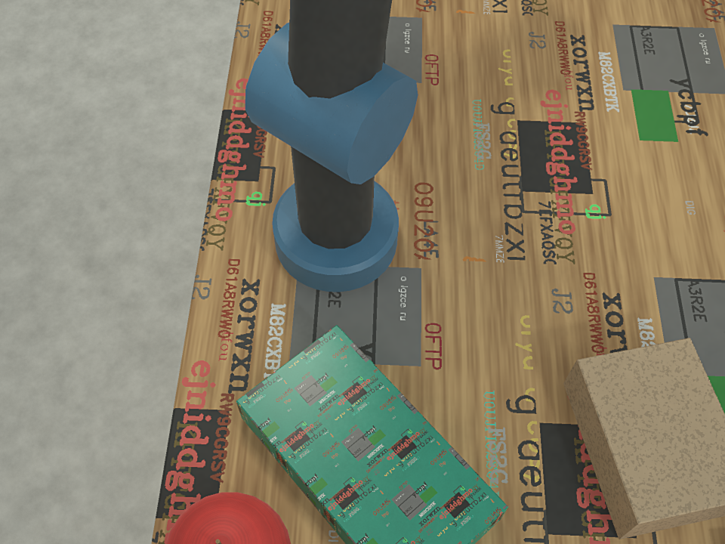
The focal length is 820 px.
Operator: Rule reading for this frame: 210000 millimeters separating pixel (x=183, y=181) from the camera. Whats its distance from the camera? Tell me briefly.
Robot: That 210000 millimeters doesn't fit this picture. I'd estimate 1839 millimeters.
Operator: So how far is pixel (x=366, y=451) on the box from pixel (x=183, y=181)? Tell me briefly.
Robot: ~1377 millimeters
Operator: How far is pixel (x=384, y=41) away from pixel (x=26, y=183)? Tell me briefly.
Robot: 1541 millimeters or so.
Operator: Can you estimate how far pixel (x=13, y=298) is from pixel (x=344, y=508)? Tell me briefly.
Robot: approx 1344 millimeters
